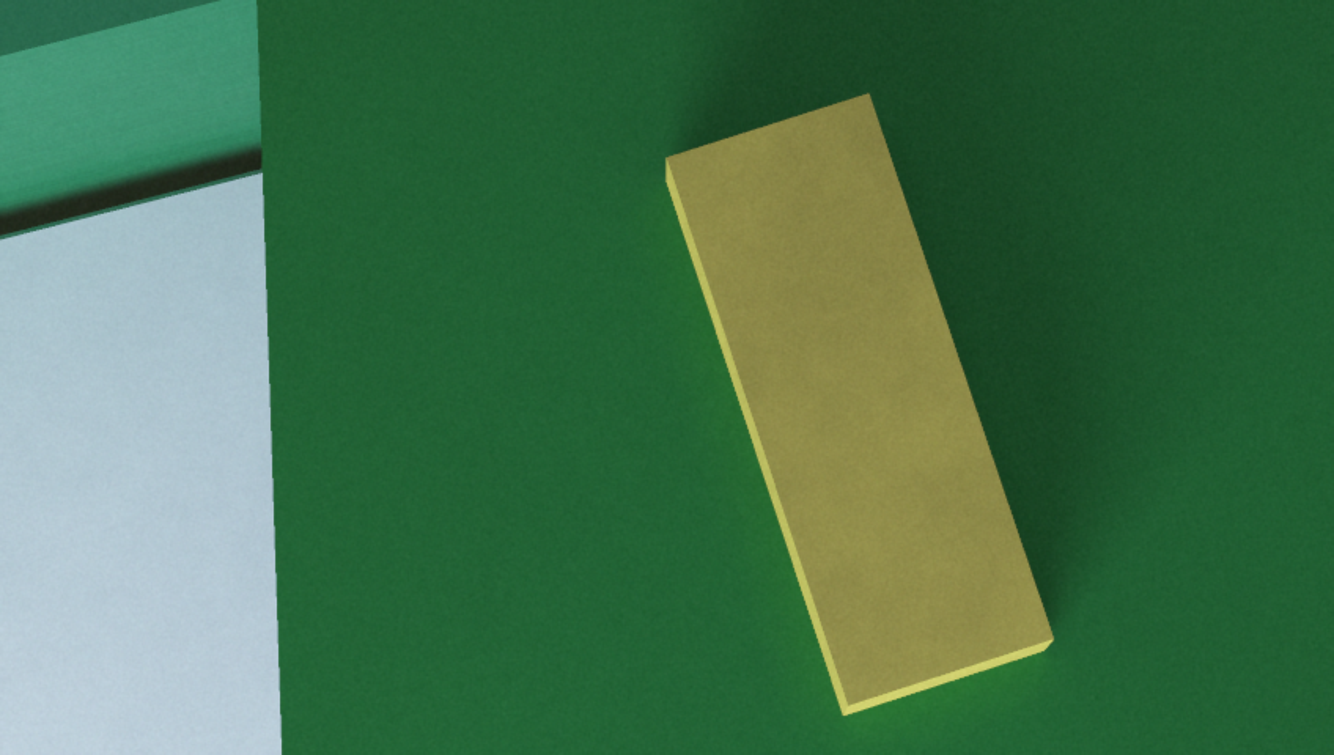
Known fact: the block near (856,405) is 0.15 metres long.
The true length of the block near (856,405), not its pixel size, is 0.15 metres.
